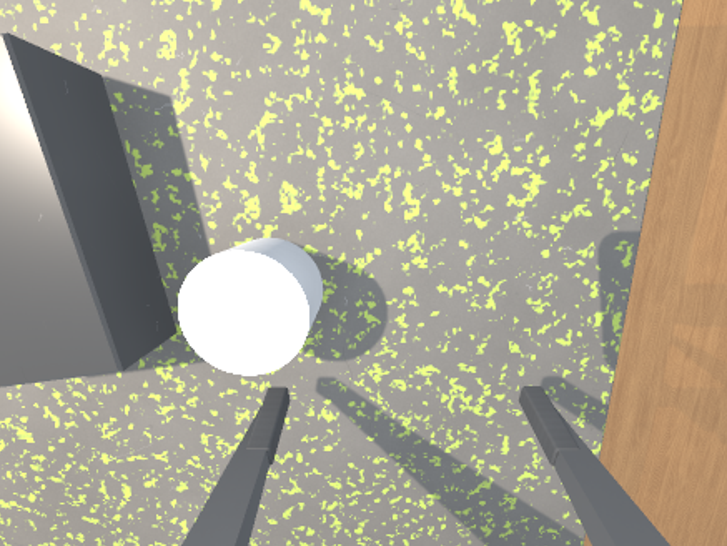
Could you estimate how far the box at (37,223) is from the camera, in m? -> 0.09 m
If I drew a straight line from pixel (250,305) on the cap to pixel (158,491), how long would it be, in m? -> 0.11 m
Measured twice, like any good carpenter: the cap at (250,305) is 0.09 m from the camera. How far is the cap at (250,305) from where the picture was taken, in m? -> 0.09 m
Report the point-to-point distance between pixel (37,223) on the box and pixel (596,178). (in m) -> 0.16 m
